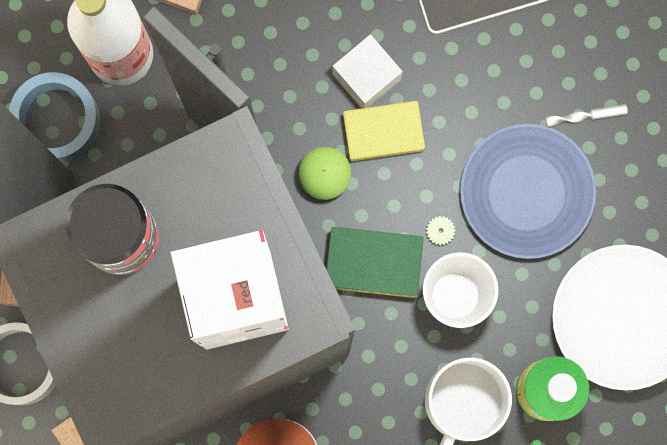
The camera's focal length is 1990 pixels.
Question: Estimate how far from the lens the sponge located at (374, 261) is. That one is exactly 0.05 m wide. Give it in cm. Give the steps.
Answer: Real size = 5.0 cm (from the question)
Edge pixels: (371, 293), (377, 231)
Size in pixels = √((377 − 371)² + (293 − 231)²) = 62 px
Distance from the camera = focal length × real size ÷ size in pixels = 1990 × 5.0 ÷ 62 = 160.5 cm
